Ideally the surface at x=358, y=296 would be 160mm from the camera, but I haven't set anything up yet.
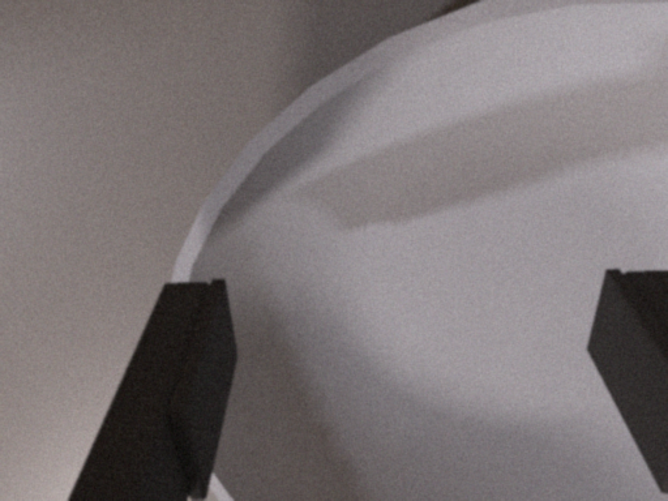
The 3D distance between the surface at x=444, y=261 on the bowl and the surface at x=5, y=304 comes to 109mm.
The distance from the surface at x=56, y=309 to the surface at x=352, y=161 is 87mm.
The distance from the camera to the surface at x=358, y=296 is 141mm.
